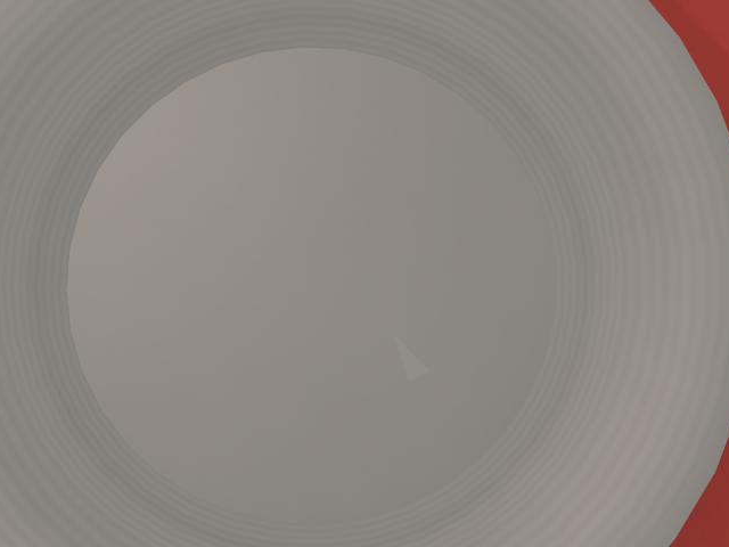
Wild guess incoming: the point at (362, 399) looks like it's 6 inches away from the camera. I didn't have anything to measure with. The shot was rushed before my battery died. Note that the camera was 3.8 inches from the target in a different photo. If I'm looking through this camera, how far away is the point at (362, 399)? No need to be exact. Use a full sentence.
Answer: Seen from the camera, the point at (362, 399) lies at a depth of 14 inches.
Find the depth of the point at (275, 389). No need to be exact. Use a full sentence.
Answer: The camera sees the point at (275, 389) at a depth of 14 inches.
